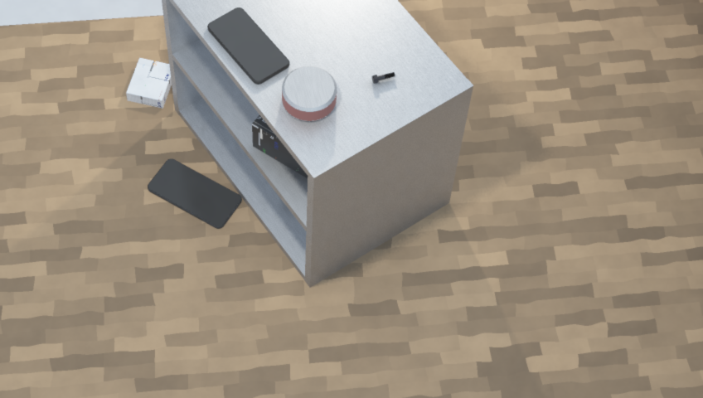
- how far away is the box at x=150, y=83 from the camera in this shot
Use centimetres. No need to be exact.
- 260 cm
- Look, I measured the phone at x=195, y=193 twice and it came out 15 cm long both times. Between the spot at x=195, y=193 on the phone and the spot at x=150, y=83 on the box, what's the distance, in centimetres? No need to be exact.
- 23 cm
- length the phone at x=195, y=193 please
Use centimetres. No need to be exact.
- 15 cm
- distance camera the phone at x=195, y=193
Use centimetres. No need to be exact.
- 233 cm
